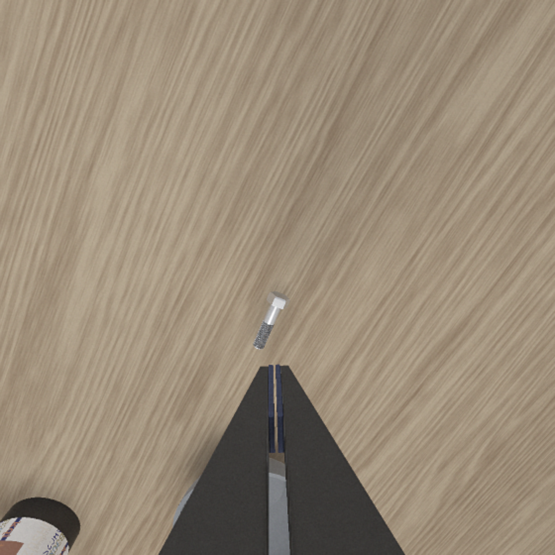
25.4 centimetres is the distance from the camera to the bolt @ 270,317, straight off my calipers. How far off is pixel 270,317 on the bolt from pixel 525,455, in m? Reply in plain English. From pixel 270,317 on the bolt to pixel 525,455 it is 0.337 m.
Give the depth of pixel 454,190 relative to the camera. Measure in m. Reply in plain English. In camera coordinates, pixel 454,190 has a depth of 0.244 m.
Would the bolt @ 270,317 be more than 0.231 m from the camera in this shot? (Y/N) Y.
